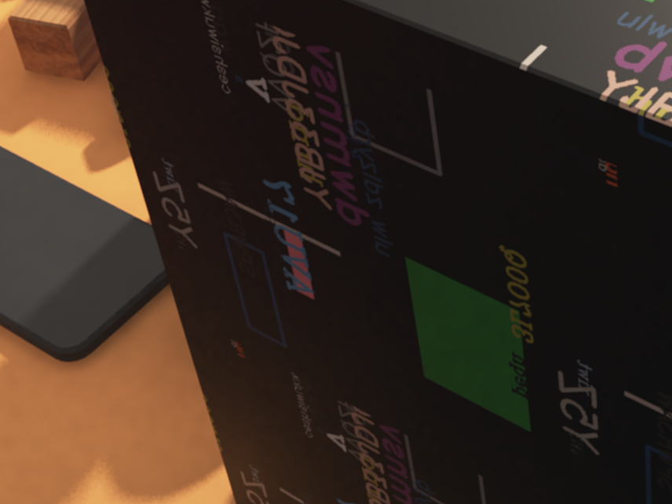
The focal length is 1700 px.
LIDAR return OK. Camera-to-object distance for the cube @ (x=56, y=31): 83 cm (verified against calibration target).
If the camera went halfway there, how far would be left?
41.5 cm.
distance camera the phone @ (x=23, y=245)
75.8 cm.
